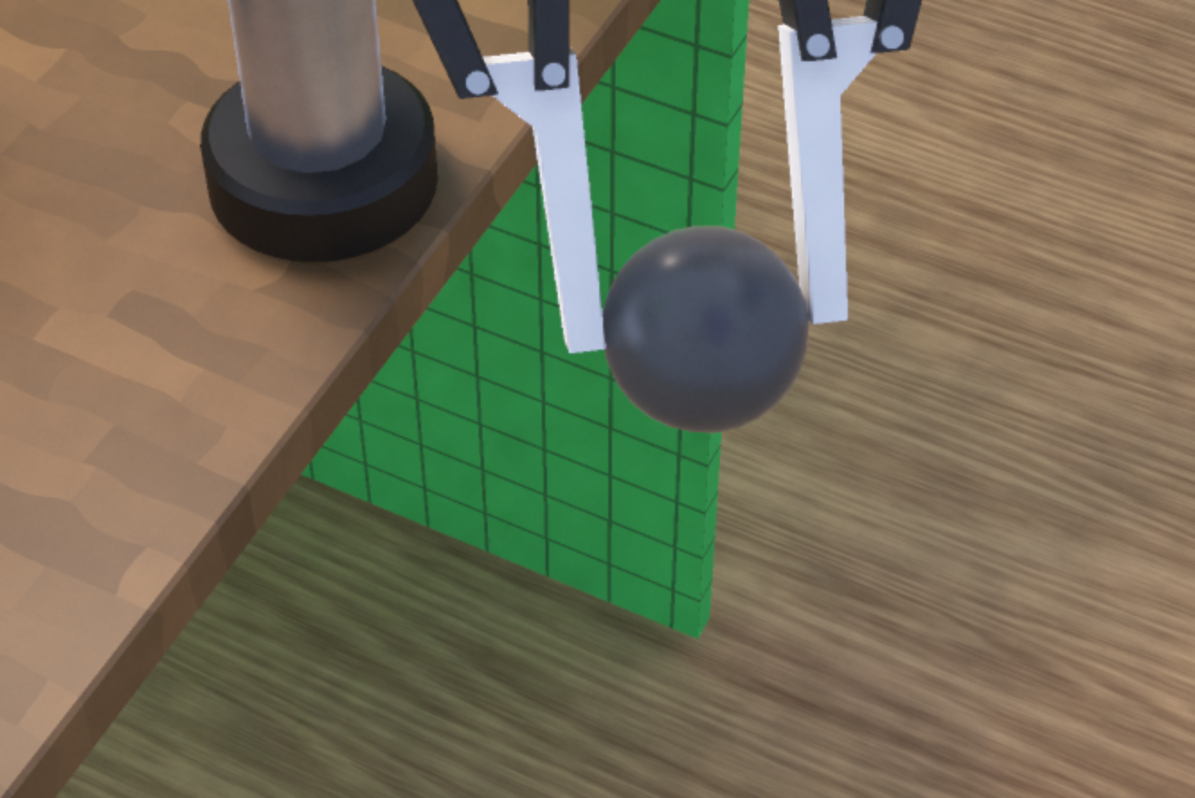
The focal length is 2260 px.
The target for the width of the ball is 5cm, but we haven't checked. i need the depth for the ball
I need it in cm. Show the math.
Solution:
Physical span ≈ 4.1 cm
Edge pixels: (603, 328), (807, 328)
Apparent span = 807 − 603 = 204 px
Depth = focal length × physical span ÷ apparent span = 2260 × 4.1 ÷ 204 = 45.4 cm
